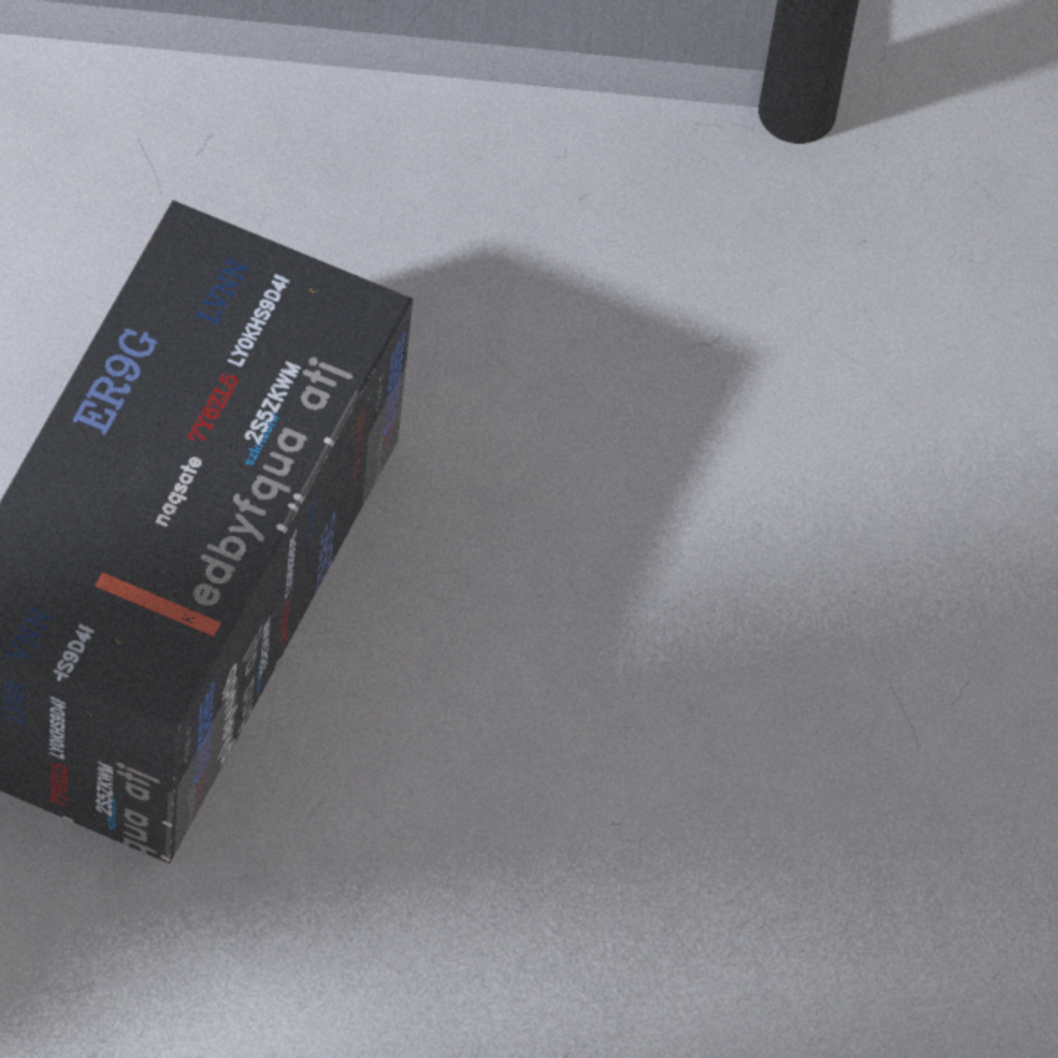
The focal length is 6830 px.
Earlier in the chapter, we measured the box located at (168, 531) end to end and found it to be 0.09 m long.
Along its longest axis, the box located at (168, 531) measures 0.09 m.
